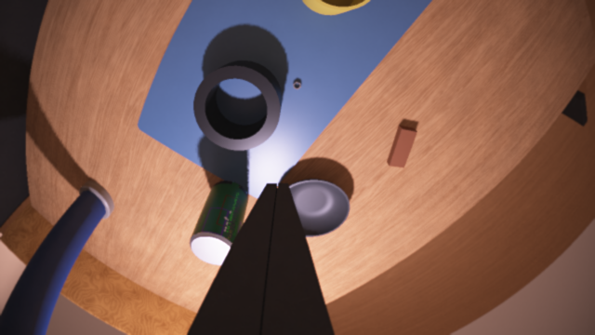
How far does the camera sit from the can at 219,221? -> 304 millimetres
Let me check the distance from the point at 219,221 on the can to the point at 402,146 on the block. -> 278 millimetres
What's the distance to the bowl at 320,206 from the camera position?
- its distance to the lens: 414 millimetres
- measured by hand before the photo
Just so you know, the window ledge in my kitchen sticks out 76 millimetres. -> 414 millimetres
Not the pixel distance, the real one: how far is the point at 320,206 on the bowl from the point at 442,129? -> 242 millimetres
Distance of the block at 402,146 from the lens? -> 343 millimetres
